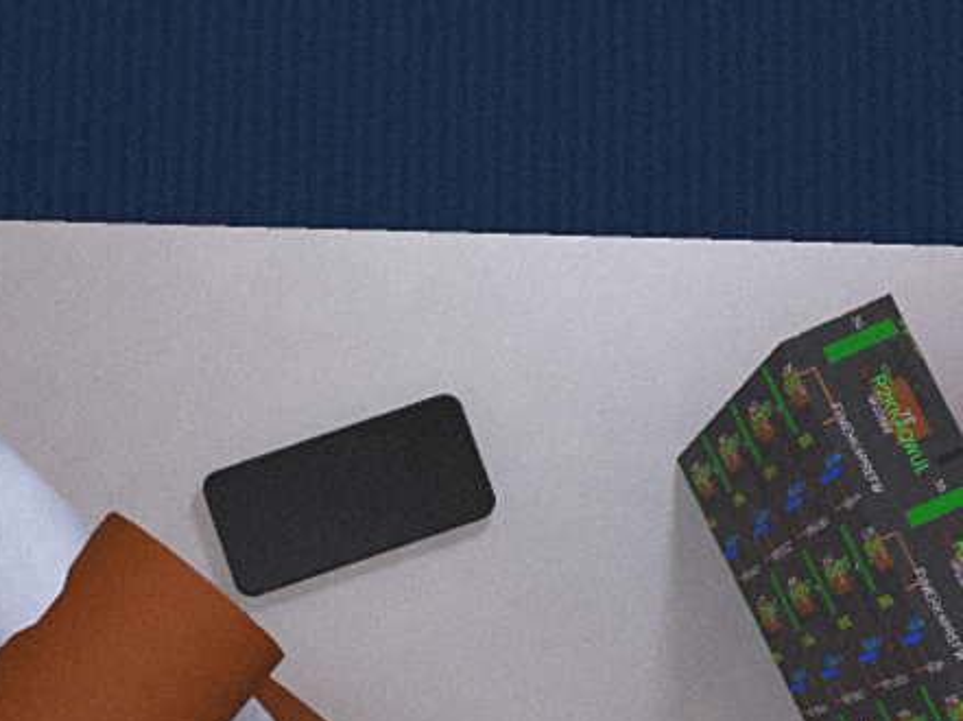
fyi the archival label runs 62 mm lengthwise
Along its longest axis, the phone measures 157 mm.
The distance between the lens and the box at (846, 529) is 1166 mm.
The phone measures 75 mm across.
